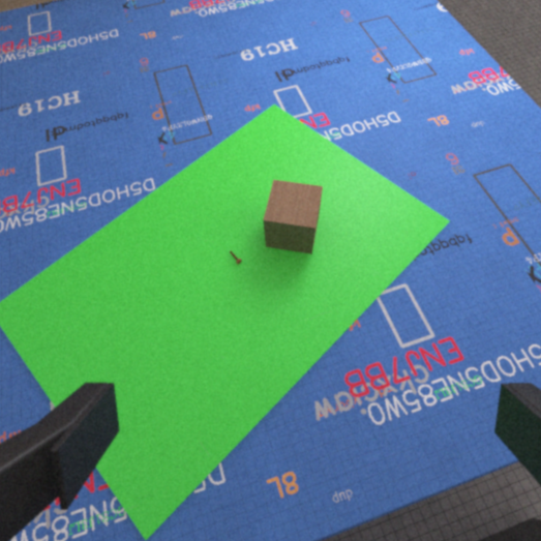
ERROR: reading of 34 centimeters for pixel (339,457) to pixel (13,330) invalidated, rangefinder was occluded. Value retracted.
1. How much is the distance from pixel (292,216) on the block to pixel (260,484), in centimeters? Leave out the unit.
26
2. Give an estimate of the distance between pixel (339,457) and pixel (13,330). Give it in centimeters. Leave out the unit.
37
